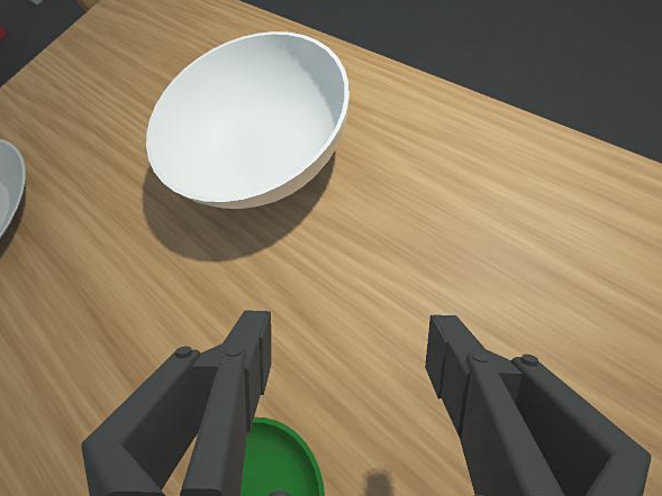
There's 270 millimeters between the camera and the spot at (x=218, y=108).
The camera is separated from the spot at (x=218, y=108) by 270 millimeters.
